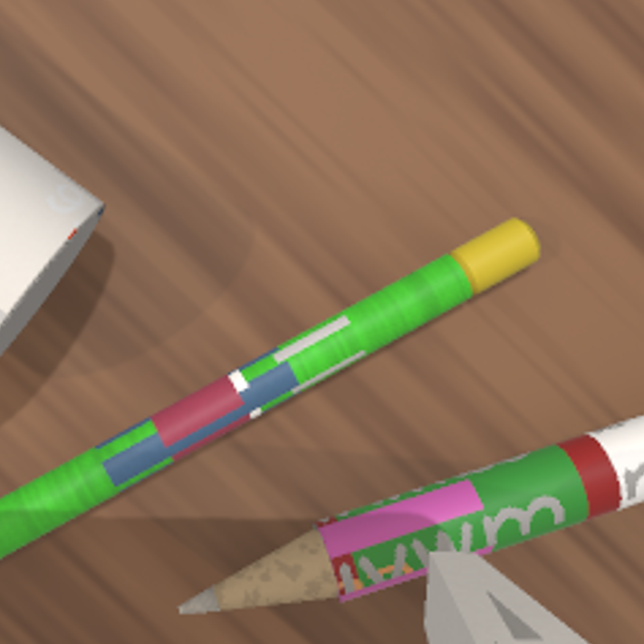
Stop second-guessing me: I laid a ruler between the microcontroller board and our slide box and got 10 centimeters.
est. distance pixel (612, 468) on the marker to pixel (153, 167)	8.2 centimeters
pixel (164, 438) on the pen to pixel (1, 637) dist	4 centimeters
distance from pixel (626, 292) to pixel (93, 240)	8.6 centimeters
